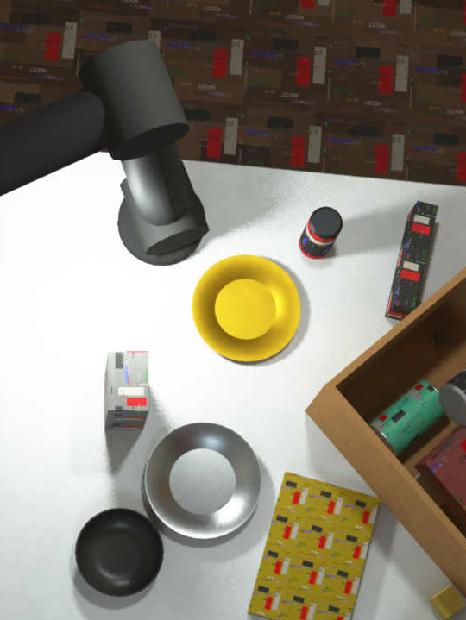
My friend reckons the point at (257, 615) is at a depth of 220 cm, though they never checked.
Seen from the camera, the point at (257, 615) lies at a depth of 294 cm.
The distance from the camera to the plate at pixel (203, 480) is 297 cm.
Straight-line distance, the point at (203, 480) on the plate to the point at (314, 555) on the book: 21 cm.
